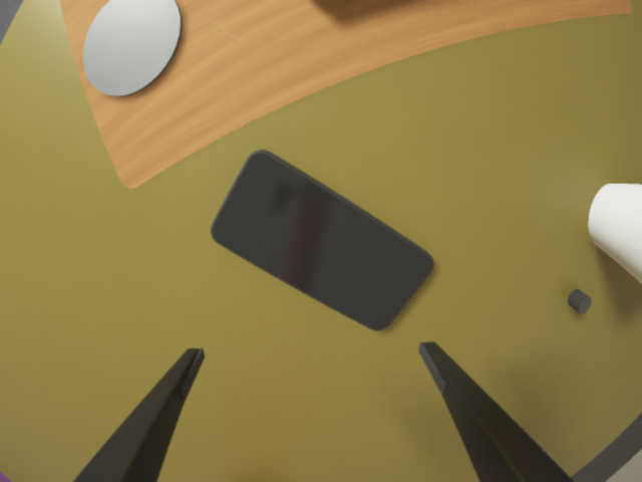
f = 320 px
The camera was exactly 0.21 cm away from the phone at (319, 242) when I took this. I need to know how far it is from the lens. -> Roughly 0.21 meters. The 0.21 cm figure must have the wrong number or unit.
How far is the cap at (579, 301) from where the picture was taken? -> 0.22 meters
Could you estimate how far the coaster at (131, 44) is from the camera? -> 0.17 meters
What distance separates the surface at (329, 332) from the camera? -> 0.24 meters
